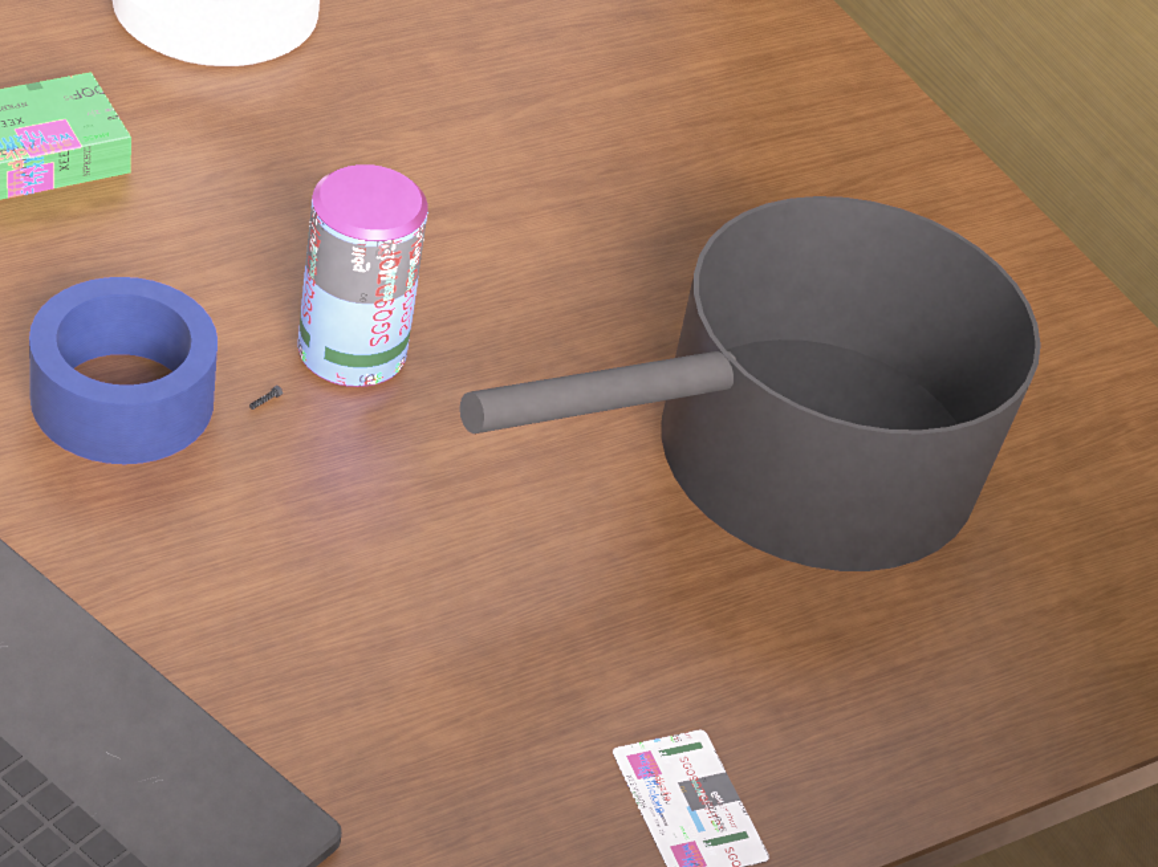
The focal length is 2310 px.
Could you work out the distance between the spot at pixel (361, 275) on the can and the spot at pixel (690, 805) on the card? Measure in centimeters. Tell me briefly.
Somewhere around 35.4 centimetres.

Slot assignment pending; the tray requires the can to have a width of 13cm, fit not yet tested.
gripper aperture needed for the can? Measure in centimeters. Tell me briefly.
Looks like 6.4 centimetres.

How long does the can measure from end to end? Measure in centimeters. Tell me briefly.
That's around 13.1 centimetres.

